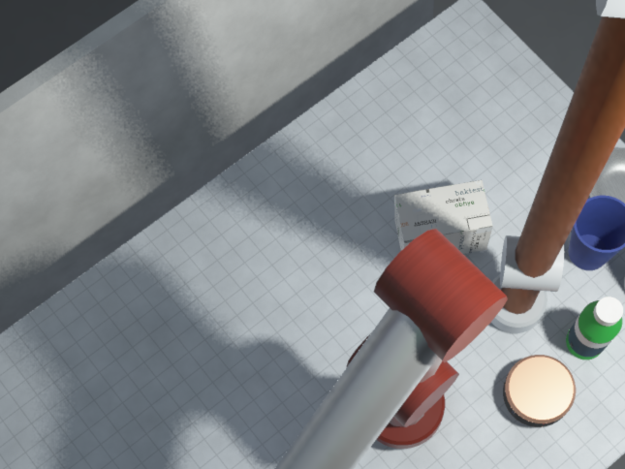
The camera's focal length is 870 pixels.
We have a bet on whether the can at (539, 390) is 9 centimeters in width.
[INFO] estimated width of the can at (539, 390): 8.9 centimeters
